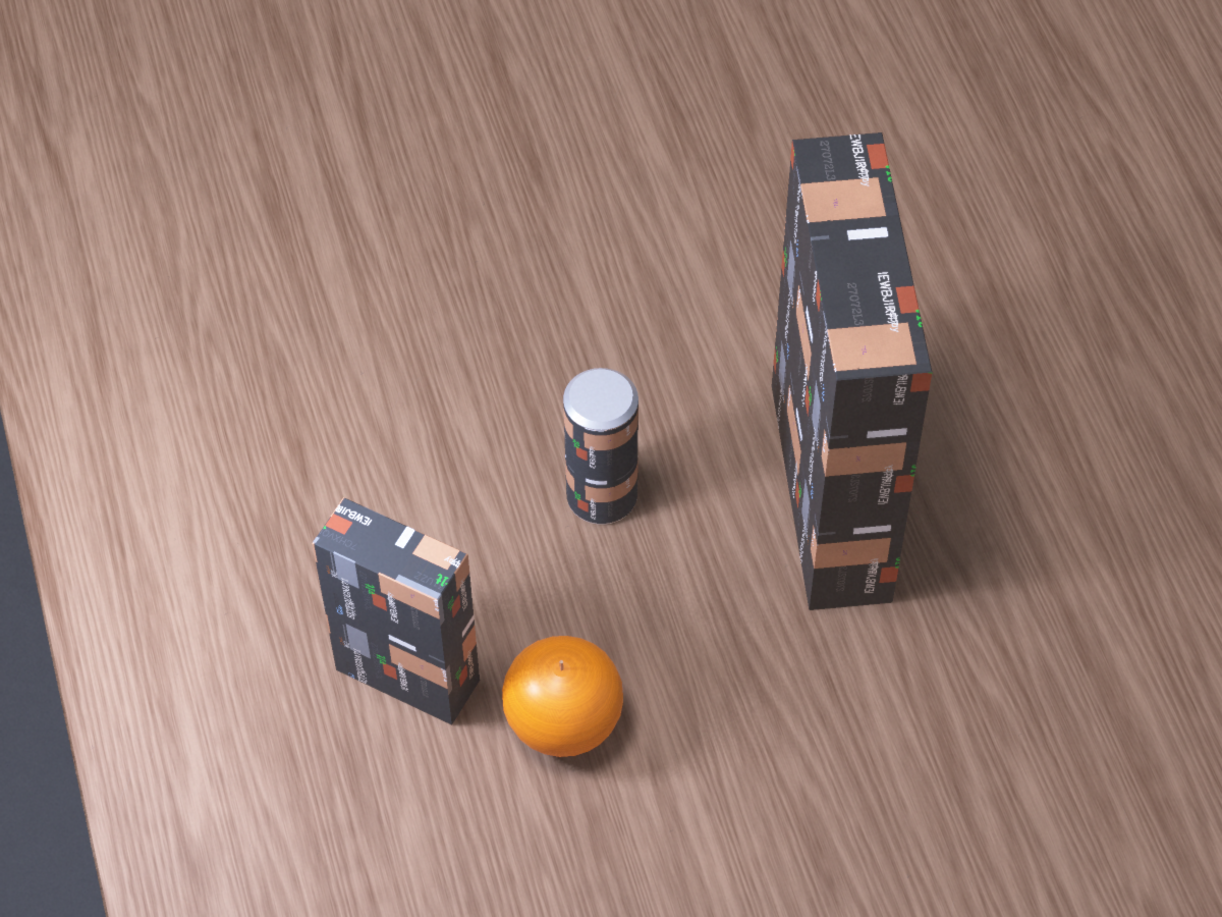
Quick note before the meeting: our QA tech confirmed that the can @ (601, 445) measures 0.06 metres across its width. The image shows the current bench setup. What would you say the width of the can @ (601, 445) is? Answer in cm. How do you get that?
True size = 6.0 cm (as stated)
So the width is 6.0 cm.
